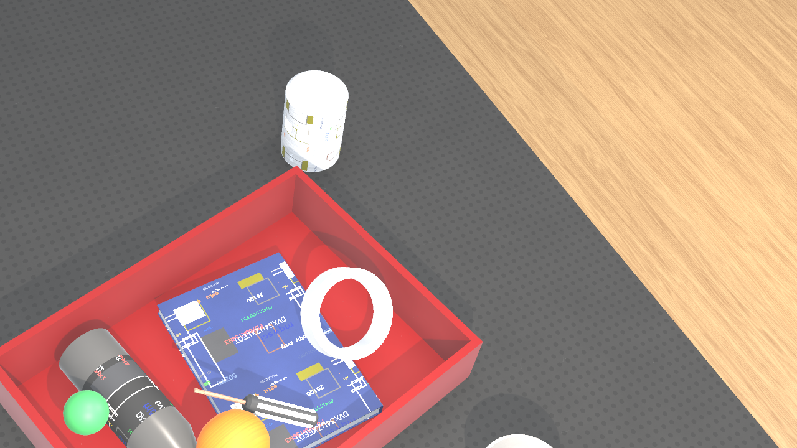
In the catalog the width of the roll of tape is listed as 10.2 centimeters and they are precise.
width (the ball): 4.2 centimeters
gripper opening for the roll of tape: 10.2 centimeters
